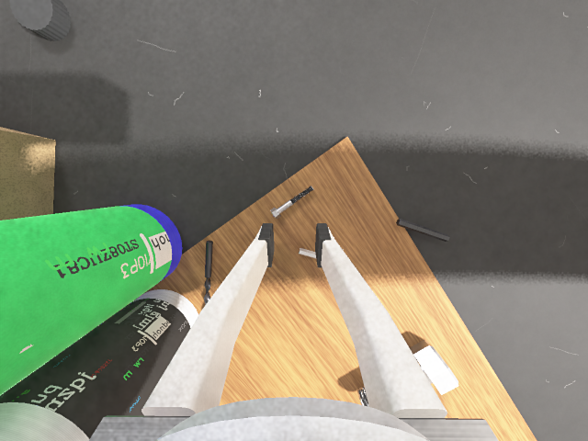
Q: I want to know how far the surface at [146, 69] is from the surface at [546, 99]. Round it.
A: 30 centimetres
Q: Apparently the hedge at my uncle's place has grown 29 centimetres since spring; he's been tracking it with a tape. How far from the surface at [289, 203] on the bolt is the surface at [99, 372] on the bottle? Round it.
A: 15 centimetres
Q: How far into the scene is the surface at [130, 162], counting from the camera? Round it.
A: 17 centimetres
